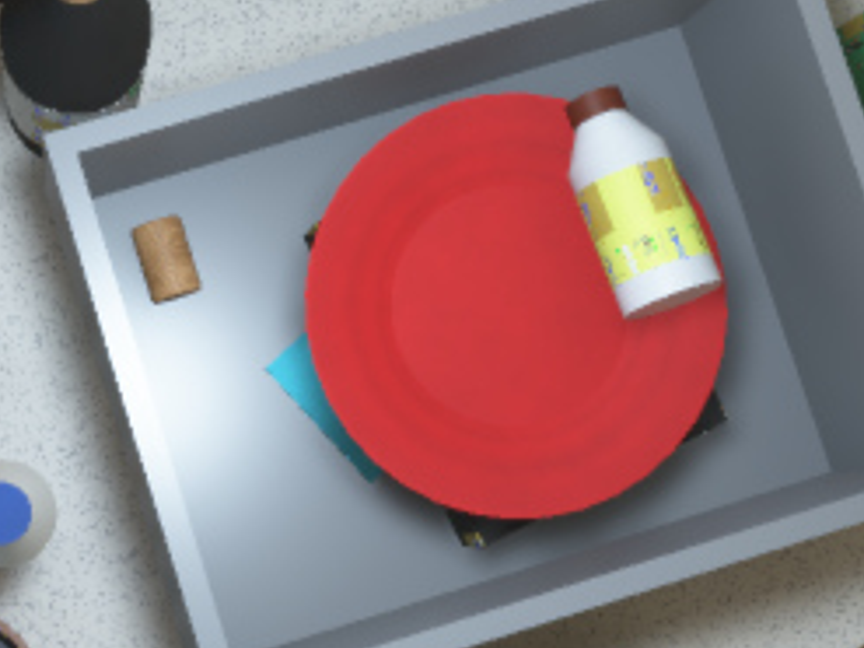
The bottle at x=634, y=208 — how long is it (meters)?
close to 0.12 m
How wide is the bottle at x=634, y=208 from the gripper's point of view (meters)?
The bottle at x=634, y=208: about 0.052 m.
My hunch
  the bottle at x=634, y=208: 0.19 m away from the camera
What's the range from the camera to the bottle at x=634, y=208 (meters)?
1.034 m from the camera.
